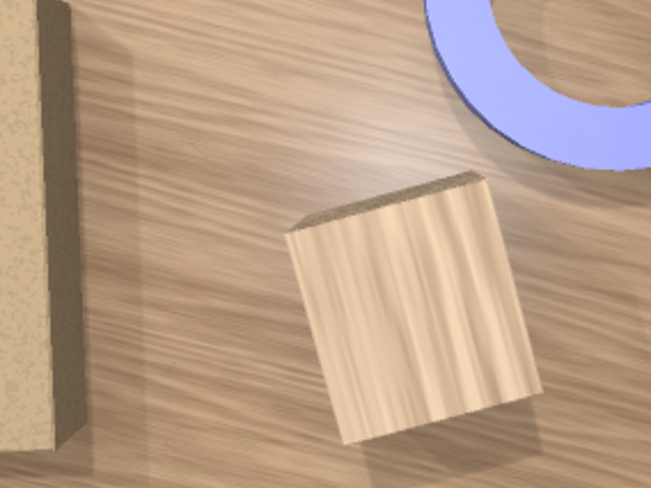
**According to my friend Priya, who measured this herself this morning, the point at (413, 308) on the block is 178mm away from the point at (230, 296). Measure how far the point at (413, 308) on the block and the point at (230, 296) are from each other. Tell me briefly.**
178mm

